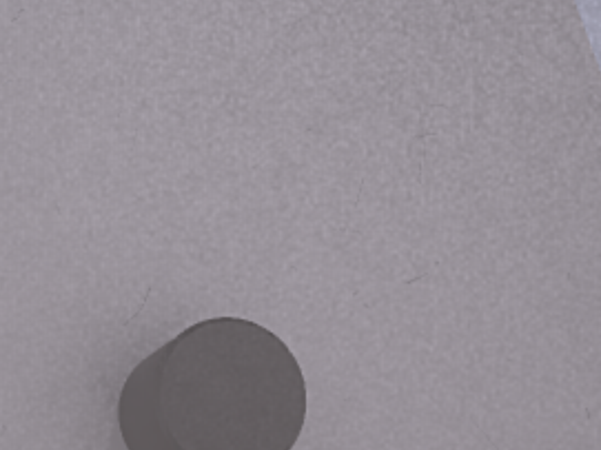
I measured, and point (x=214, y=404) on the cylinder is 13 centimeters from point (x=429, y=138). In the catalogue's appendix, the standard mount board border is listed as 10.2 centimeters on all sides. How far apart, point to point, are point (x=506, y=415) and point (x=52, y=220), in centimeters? 14.5 centimeters
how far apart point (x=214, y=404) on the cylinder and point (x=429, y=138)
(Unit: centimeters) 13 centimeters
